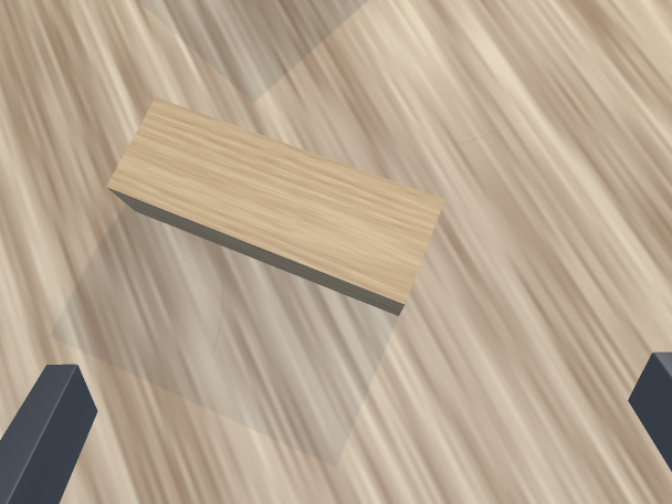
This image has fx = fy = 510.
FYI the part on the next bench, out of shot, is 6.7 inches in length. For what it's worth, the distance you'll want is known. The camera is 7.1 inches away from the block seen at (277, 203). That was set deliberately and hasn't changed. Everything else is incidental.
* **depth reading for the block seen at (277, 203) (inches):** 7.1
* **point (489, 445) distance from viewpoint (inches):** 7.1
